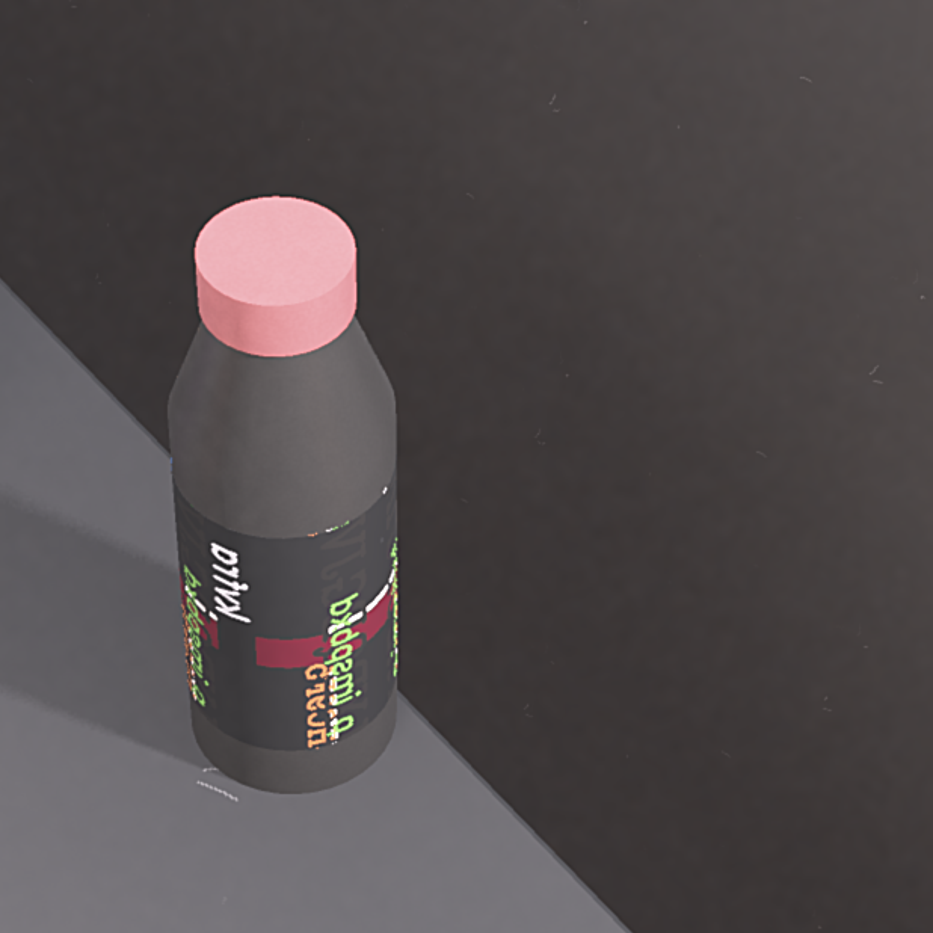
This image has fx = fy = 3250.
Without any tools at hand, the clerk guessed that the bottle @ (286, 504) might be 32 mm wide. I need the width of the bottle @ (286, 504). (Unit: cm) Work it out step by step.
Distance: about 64.3 cm
Edge pixels: (175, 499), (396, 492)
Apparent span = sqrt((396 - 175)^2 + (499 - 492)^2) = 221 px
Real span = distance * apparent span / focal length = 64.3 * 221 / 3250 = 4.4 cm
